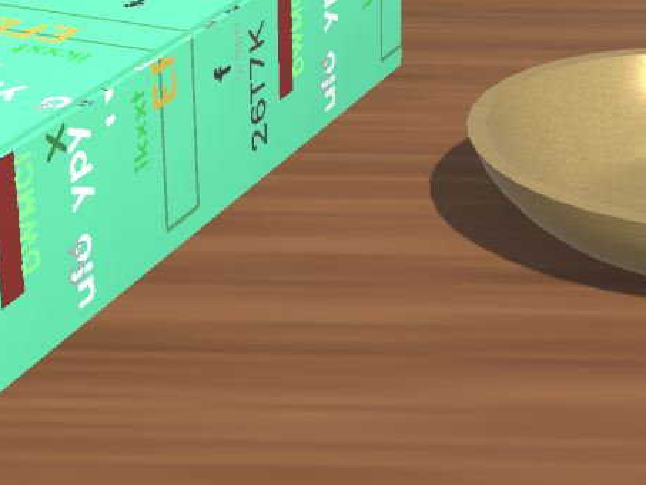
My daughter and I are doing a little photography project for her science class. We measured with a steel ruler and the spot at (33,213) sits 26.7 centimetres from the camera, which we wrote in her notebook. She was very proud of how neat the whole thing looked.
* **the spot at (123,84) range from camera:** 28.4 centimetres
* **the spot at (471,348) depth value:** 27.6 centimetres
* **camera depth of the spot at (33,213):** 26.7 centimetres
